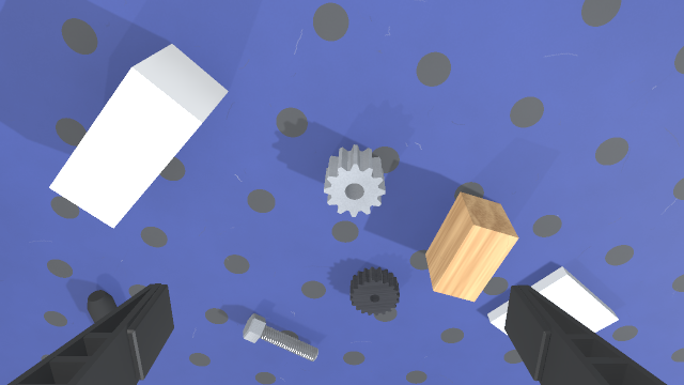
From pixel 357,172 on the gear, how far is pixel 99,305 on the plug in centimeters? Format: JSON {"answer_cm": 19.9}
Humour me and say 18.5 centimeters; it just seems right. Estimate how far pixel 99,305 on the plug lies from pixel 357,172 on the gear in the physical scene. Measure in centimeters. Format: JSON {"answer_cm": 19.9}
